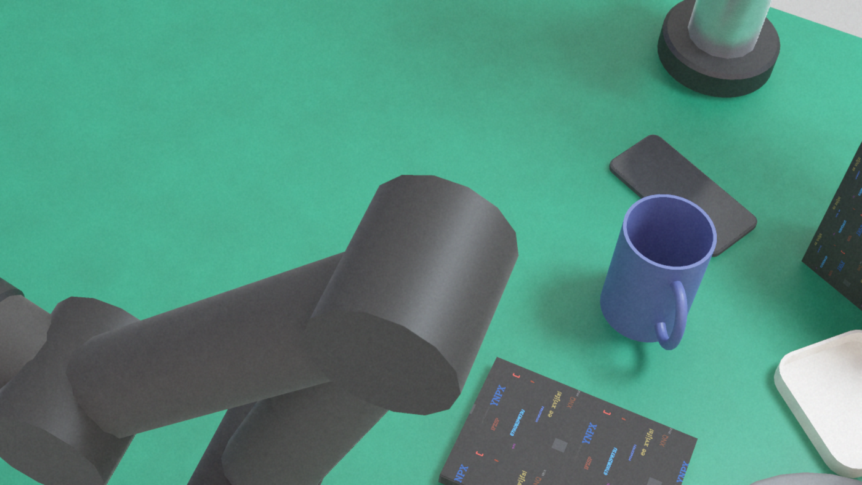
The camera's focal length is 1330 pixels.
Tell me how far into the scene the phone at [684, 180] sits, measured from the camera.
1.304m.
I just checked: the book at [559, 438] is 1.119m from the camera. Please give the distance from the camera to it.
1.119m.
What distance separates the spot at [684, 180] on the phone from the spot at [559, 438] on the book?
0.323m.
